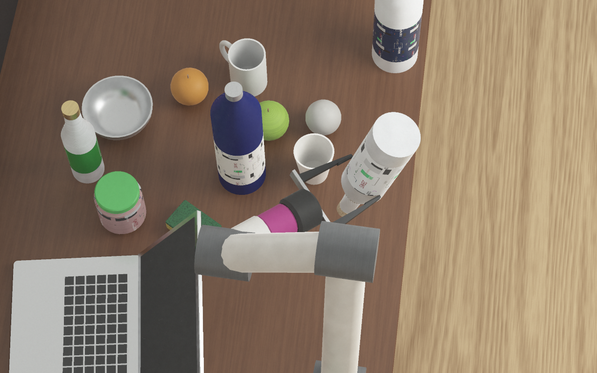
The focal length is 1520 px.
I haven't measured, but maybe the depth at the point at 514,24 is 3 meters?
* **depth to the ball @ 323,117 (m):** 2.8
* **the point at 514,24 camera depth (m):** 3.8
